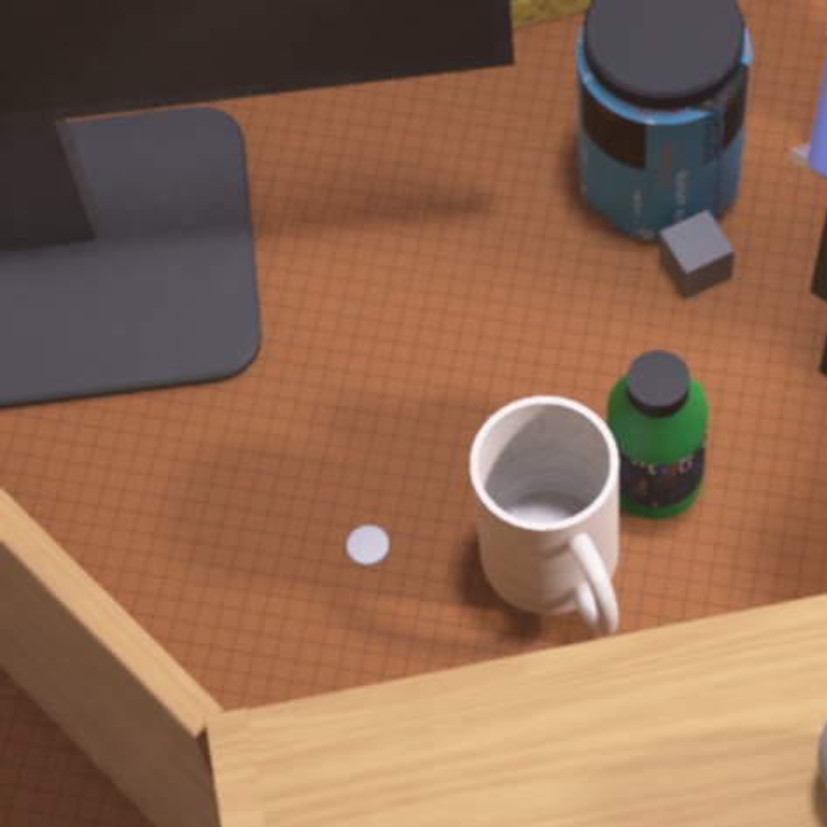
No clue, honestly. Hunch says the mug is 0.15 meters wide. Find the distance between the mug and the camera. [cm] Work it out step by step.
Physical span ≈ 6.5 cm
Edge pixels: (478, 517), (616, 516)
Span in the image = √((616 - 478)² + (517 - 516)²) = 138 px
Focal length ≈ 2530 px
Depth = focal length × physical span / span in the image = 2530 × 6.5 / 138 = 119.2 cm
